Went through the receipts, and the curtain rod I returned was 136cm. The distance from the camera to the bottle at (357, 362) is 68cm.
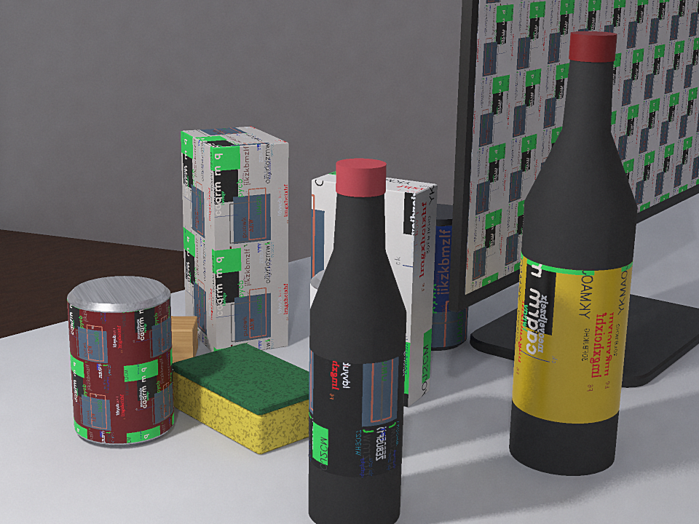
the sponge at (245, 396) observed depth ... 82.4cm.
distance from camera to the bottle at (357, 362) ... 68cm.
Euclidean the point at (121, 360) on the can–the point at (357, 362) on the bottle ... 20.4cm.
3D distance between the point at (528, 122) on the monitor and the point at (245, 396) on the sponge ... 29.5cm.
